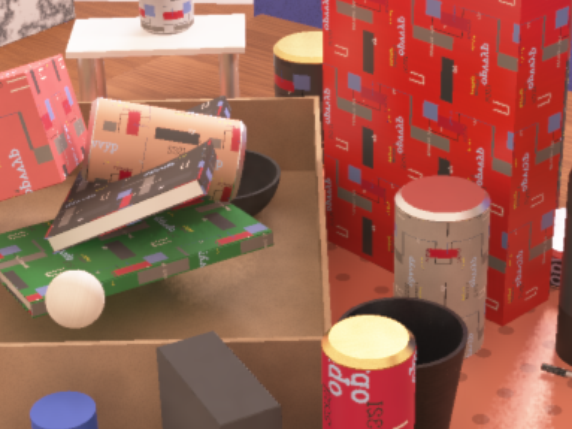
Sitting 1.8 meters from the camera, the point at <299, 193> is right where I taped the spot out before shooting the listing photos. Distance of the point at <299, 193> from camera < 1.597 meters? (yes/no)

No

